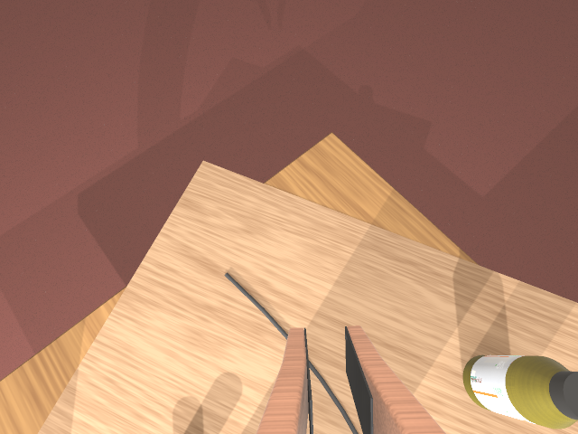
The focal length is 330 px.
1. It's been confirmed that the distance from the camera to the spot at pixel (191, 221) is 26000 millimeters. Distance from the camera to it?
26000 millimeters can't be right. It looks like about 389 millimeters.
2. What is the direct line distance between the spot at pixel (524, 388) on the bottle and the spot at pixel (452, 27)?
1664 millimeters
